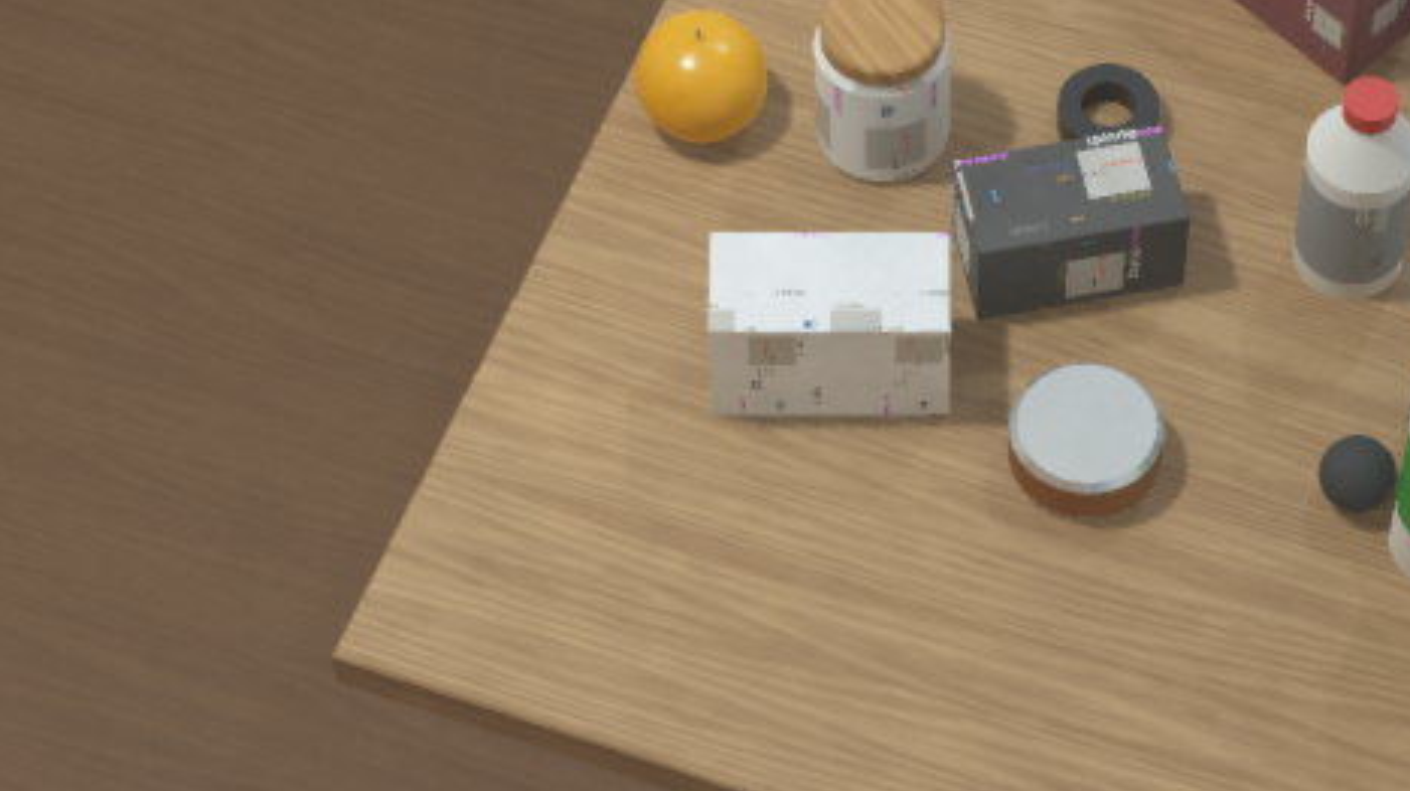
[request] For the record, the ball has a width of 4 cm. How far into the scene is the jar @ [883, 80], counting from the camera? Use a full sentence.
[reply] The distance between the lens and the jar @ [883, 80] is 233 cm.
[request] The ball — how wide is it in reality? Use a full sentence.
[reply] The ball measures 4 cm across.
